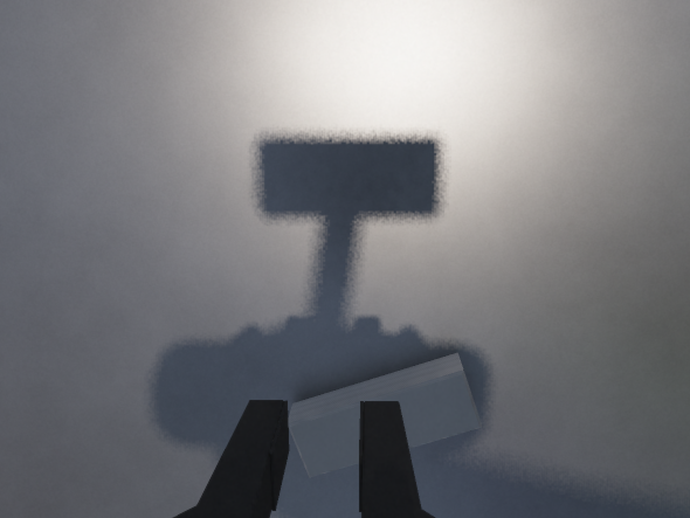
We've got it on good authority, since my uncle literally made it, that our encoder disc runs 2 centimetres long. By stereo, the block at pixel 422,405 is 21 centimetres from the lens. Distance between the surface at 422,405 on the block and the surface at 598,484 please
approx. 8 centimetres
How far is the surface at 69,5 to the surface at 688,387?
approx. 25 centimetres
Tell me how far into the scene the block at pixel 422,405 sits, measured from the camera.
21 centimetres
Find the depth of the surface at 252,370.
approx. 23 centimetres
